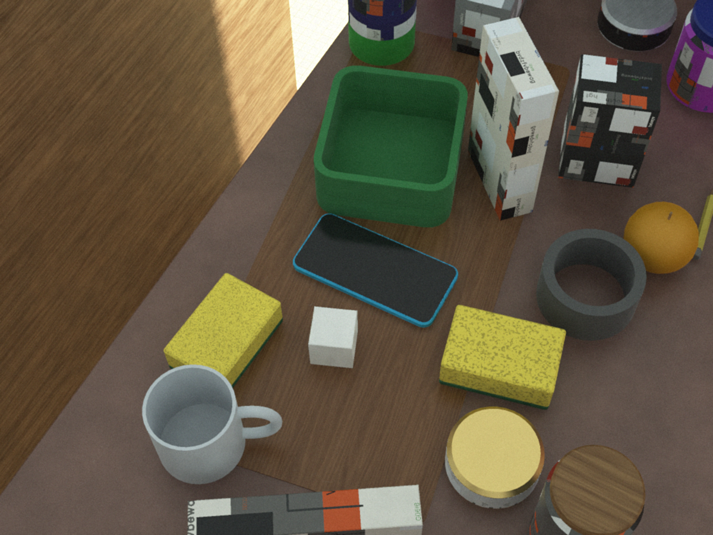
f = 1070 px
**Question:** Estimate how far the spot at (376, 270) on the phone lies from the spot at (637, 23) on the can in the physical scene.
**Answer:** My estimate is 42.6 centimeters.

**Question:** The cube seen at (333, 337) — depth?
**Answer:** Around 97.9 centimeters.

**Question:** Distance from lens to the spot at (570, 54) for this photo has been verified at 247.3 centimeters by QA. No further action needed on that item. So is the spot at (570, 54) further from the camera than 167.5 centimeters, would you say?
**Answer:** yes

